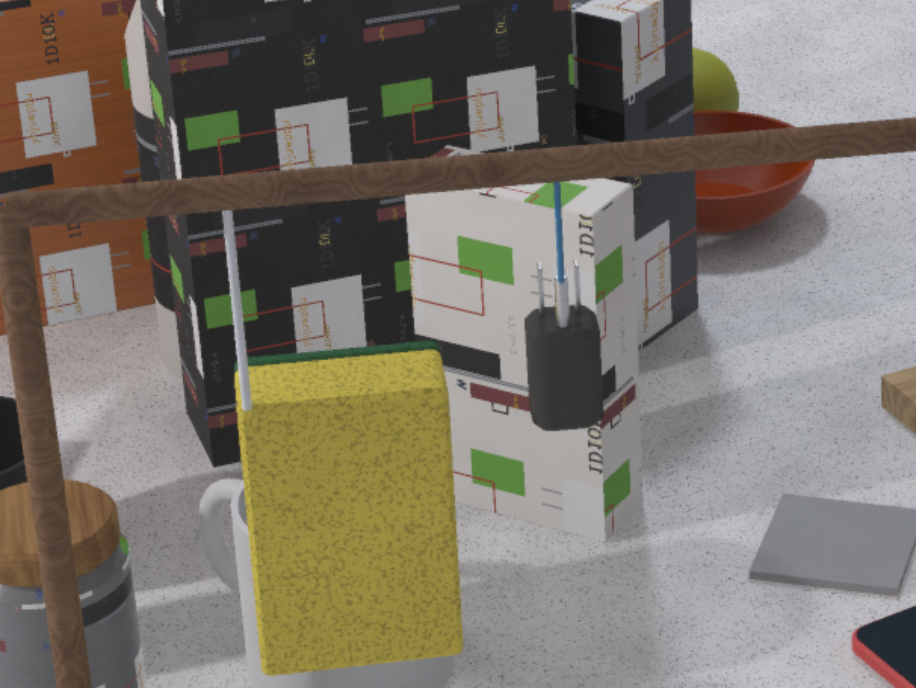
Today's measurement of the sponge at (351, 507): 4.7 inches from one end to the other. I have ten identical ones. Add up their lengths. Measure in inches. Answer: It works out to 47 inches.
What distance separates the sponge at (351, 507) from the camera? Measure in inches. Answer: The depth is 40.7 inches.
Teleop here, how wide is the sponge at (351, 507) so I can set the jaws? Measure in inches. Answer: 2.9 inches
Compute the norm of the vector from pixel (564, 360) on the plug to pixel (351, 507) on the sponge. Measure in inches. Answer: Straight line: 3.8 inches.
